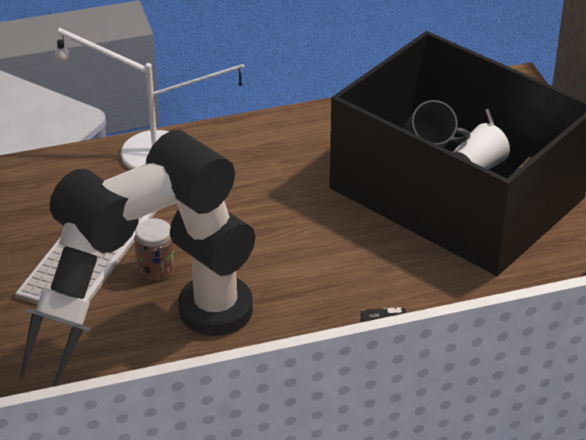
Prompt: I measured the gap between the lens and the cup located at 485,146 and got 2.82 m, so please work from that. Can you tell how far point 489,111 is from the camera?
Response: 2.87 m.

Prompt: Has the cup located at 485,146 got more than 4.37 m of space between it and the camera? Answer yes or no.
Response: No.

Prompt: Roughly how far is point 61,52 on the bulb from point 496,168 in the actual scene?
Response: 0.89 m.

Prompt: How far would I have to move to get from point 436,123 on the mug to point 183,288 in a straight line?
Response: 0.61 m.

